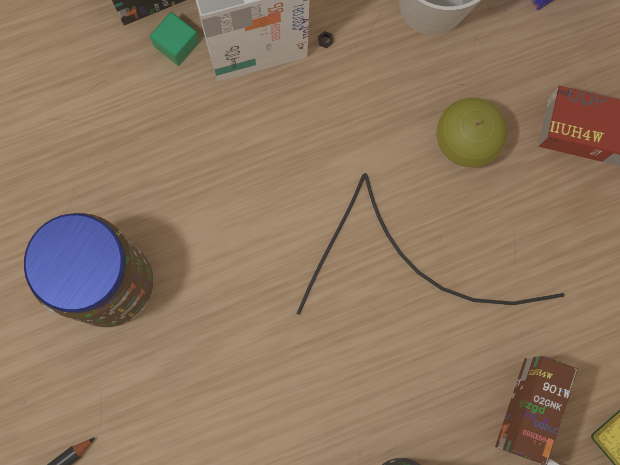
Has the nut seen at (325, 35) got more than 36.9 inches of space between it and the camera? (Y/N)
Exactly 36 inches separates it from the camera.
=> N
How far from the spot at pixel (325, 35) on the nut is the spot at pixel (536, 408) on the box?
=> 14.6 inches
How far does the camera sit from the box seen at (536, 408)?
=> 31.7 inches
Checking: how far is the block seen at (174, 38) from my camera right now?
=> 34.9 inches
